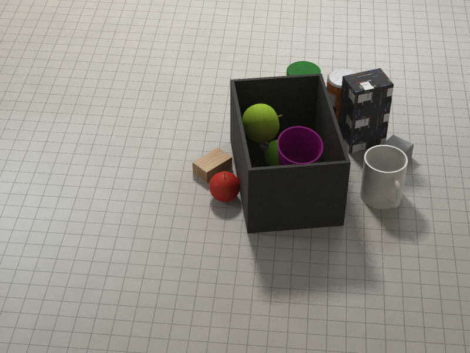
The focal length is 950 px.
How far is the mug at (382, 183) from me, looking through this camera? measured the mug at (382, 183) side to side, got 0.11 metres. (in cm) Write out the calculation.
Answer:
Actual span ≈ 11.0 cm (given)
Endpoints: (362, 174), (404, 180)
Span in pixels = √((404 − 362)² + (180 − 174)²) = 42 px
Distance from the camera = focal length × actual span ÷ span in pixels = 950 × 11.0 ÷ 42 = 248.8 cm
